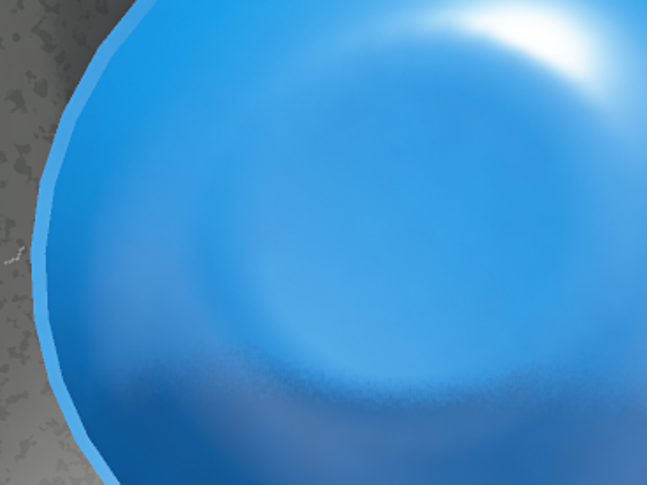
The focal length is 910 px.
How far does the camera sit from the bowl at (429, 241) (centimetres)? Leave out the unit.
22.6
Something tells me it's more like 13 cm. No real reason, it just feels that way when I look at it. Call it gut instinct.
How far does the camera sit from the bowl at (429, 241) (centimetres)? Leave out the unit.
22.6
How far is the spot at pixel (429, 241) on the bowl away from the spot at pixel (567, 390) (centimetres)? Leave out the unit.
5.2
